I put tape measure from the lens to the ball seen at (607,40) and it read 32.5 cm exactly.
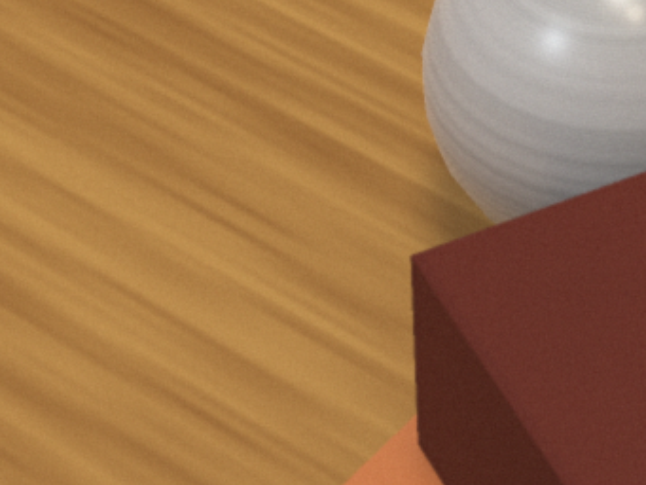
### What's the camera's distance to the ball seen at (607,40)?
32.5 cm

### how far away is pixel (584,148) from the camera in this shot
32.8 cm

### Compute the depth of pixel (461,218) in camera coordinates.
36.7 cm

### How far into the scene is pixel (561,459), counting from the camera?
29.2 cm

